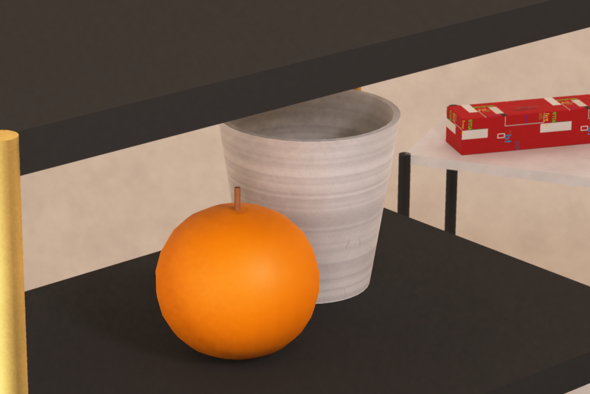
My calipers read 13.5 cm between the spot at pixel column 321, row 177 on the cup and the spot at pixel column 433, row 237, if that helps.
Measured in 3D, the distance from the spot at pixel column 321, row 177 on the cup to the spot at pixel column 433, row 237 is 13.5 cm.
